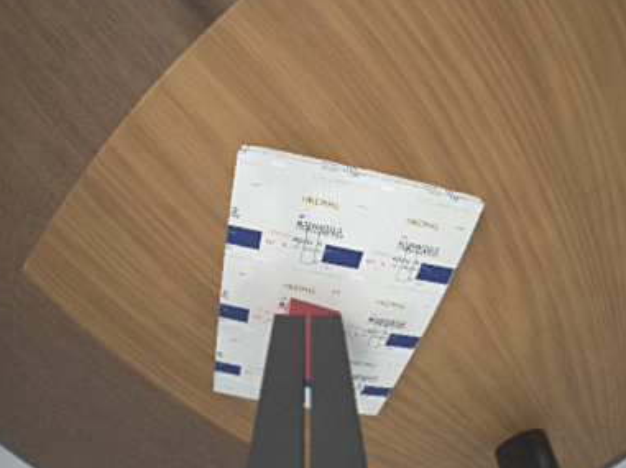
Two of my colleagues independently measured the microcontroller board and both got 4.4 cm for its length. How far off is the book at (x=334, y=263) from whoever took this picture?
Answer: 21.6 cm
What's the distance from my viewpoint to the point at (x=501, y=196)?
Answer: 20.4 cm
